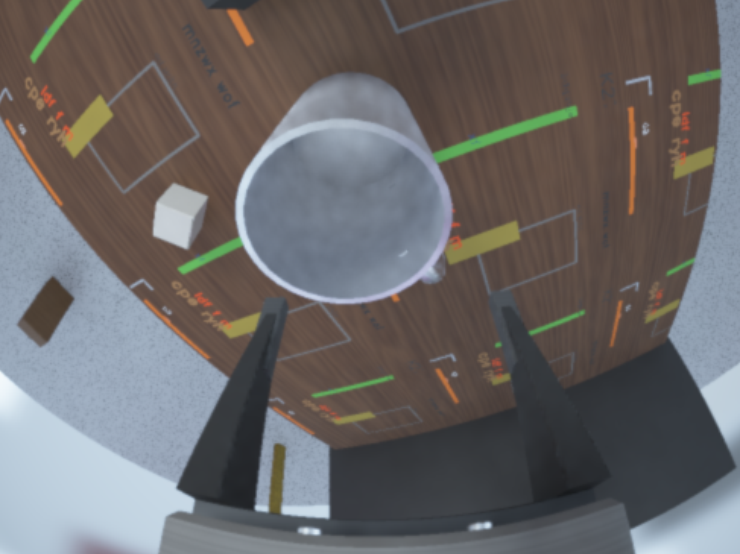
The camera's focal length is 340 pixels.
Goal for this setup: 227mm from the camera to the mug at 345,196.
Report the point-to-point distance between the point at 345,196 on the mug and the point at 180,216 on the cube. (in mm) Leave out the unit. 119
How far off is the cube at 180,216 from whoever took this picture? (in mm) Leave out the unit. 214
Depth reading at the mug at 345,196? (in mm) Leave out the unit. 225
